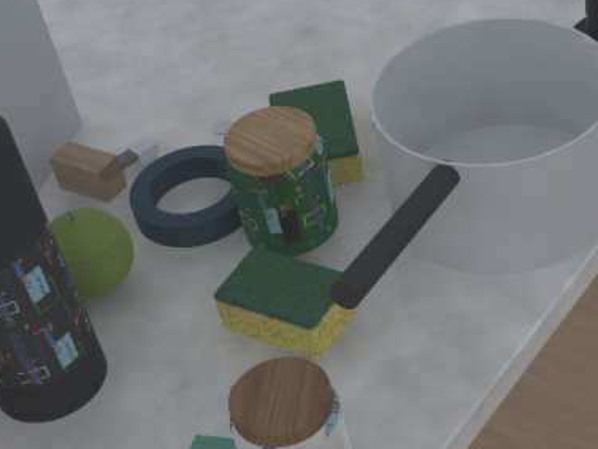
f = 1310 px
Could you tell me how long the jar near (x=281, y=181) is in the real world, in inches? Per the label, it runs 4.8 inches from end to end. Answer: 4.8 inches.
